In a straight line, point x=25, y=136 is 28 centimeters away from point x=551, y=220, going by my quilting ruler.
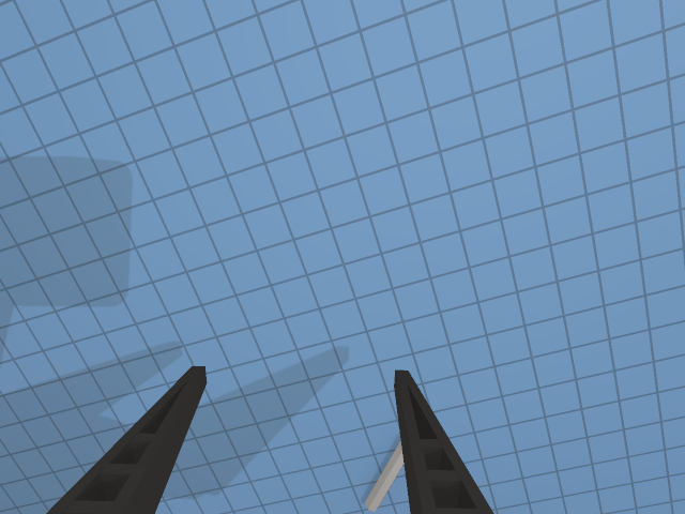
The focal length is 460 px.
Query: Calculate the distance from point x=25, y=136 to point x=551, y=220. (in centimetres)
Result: 28 centimeters
